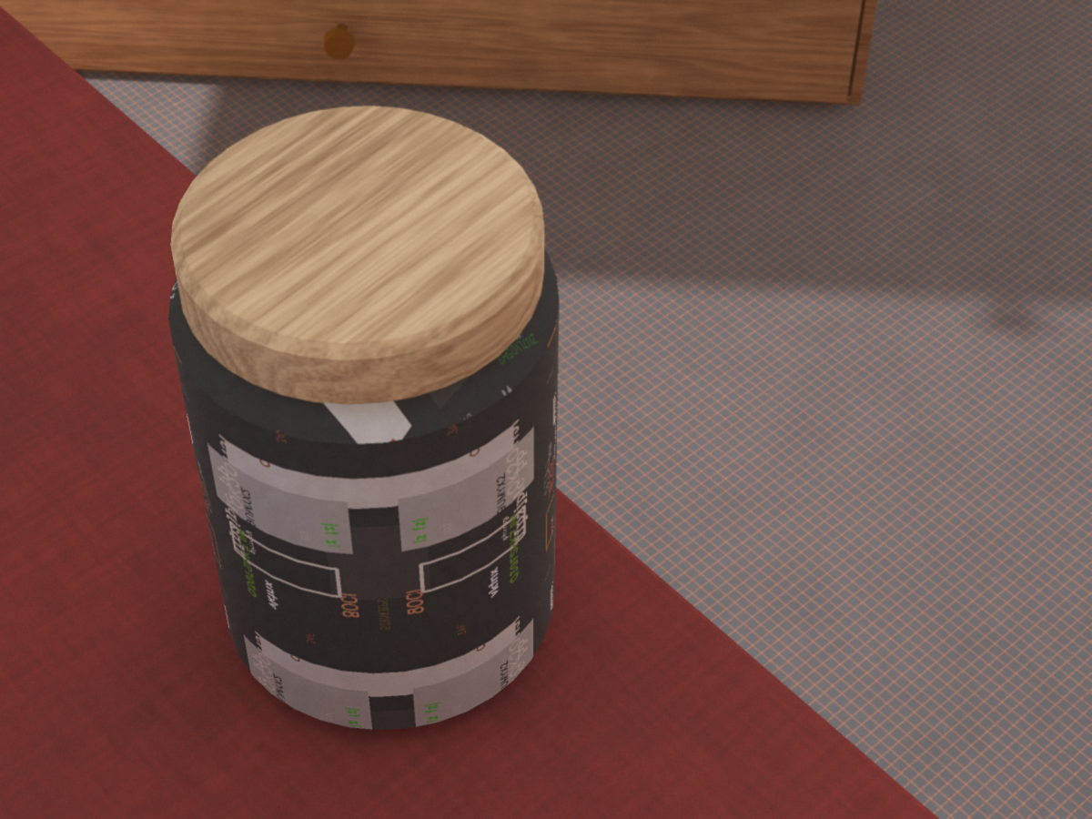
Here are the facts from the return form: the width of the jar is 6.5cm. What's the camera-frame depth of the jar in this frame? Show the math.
True size ≈ 6.5 cm, as given
Edges: (194, 452), (557, 380)
Size in pixels = √((557 − 194)² + (452 − 380)²) = 370 px
Focal length ≈ 1910 px
Distance from the camera = focal length × true size ÷ size in pixels = 1910 × 6.5 ÷ 370 = 33.6 cm
